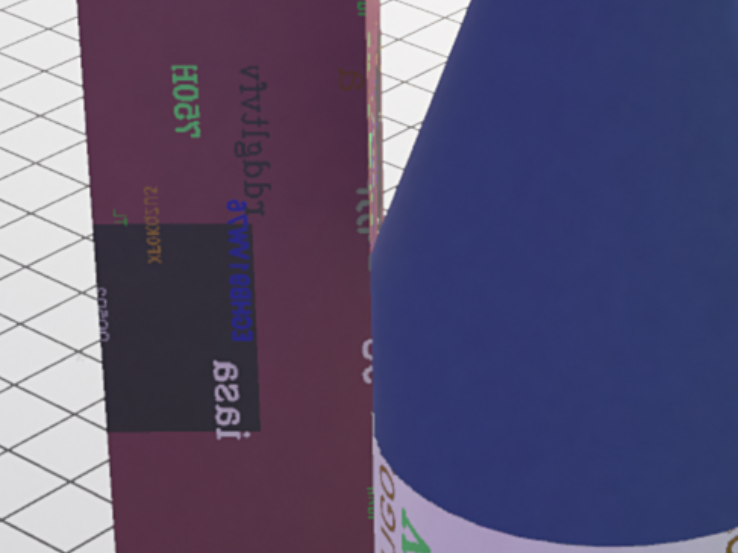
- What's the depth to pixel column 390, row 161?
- Approx. 28 in.
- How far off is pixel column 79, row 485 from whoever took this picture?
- Approx. 24 in.
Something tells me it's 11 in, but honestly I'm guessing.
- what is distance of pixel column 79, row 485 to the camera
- Approx. 24 in.
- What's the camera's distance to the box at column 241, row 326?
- Approx. 17 in.
